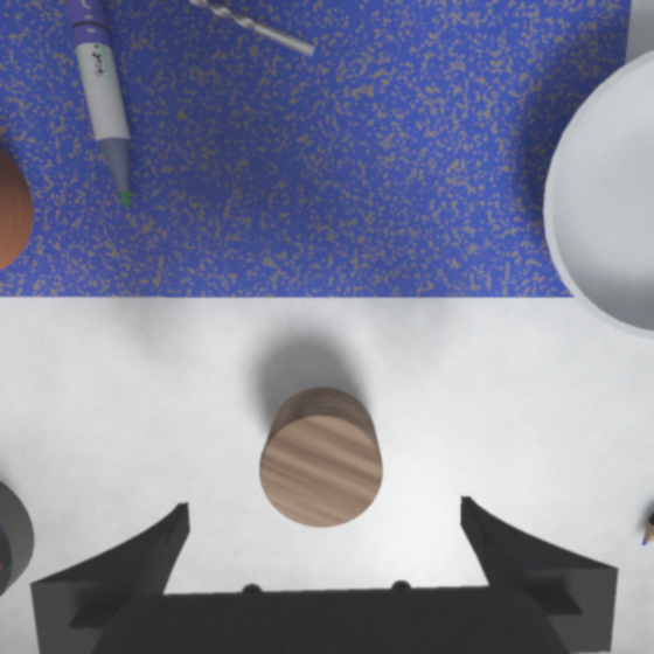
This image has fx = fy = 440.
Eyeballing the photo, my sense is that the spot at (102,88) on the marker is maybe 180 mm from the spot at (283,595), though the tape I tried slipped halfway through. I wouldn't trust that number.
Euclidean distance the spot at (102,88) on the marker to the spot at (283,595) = 175 mm.
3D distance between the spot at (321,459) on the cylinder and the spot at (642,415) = 144 mm.
